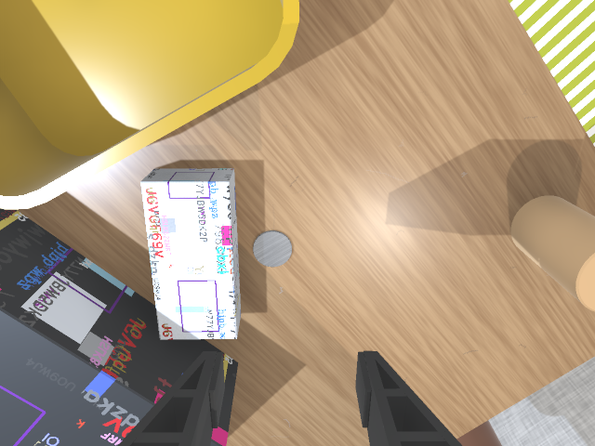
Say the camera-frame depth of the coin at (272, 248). 28.1cm
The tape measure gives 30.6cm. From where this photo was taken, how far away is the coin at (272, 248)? 30.6cm
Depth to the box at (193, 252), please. 27.4cm
